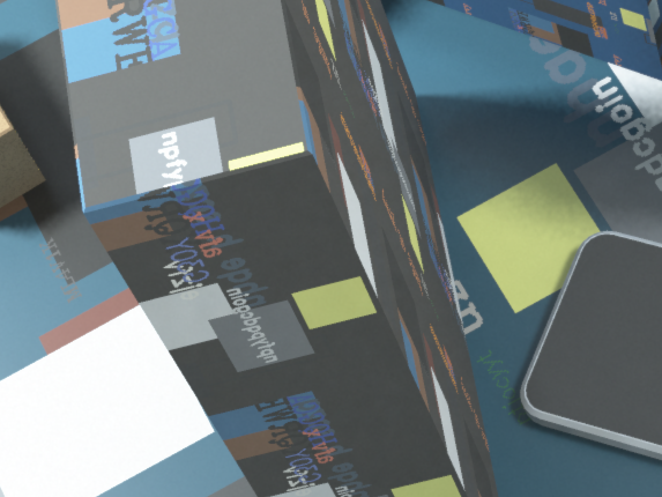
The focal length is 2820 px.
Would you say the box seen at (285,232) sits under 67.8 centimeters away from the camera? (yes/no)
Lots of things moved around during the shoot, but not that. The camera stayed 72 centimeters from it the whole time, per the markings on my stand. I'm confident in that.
No
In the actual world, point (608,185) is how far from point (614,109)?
3.3 centimeters
